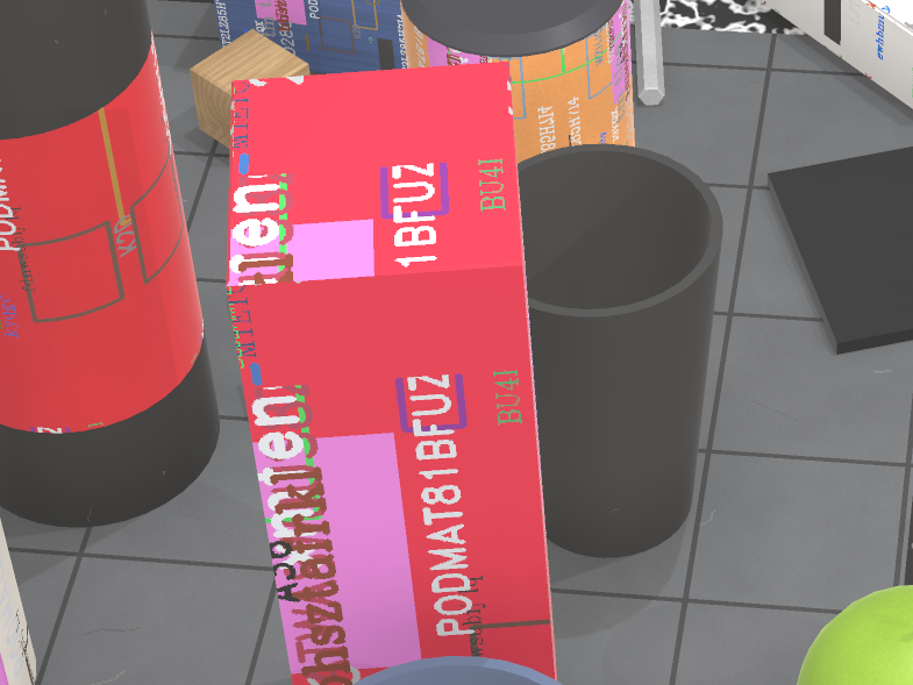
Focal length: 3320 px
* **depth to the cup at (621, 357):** 89.1 cm
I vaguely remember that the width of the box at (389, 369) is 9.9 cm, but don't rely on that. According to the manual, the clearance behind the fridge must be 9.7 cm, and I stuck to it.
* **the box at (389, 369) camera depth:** 75.3 cm
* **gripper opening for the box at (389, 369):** 6.6 cm
